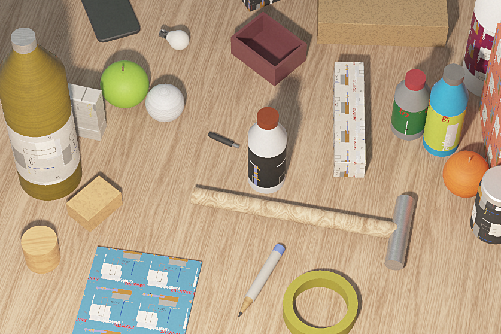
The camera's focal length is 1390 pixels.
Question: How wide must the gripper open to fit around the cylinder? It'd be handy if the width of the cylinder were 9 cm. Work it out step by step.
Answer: Depth ≈ 185.8 cm
Opposite edges: (23, 253), (58, 245)
Size in pixels = sqrt((58 - 23)^2 + (253 - 245)^2) = 36 px
True size = depth * size in pixels / focal length = 185.8 * 36 / 1390 = 4.8 cm
